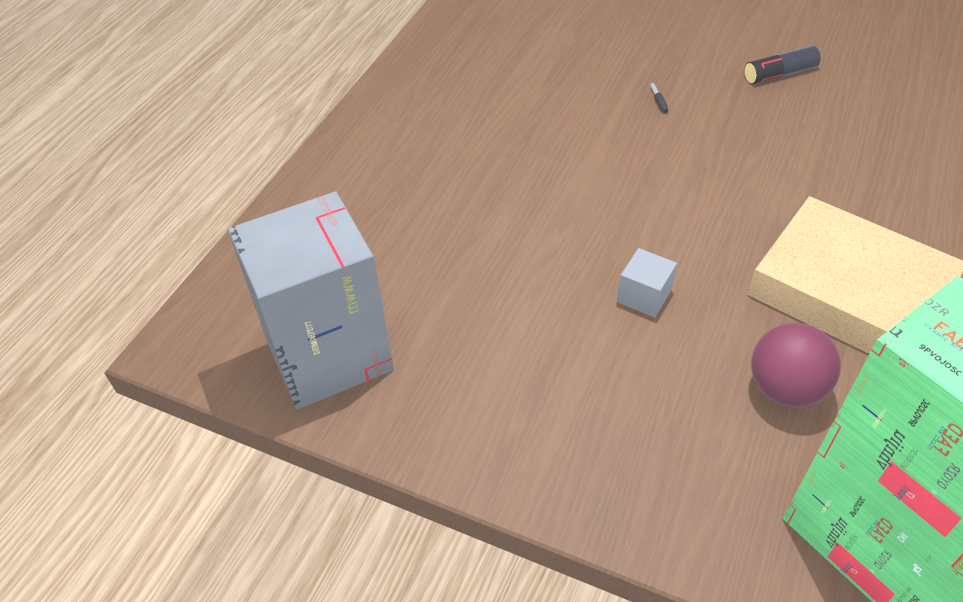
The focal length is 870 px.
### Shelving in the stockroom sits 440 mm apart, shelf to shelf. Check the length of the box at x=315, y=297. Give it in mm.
135 mm

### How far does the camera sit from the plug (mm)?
805 mm

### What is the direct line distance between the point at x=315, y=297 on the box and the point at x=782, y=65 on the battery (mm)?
526 mm

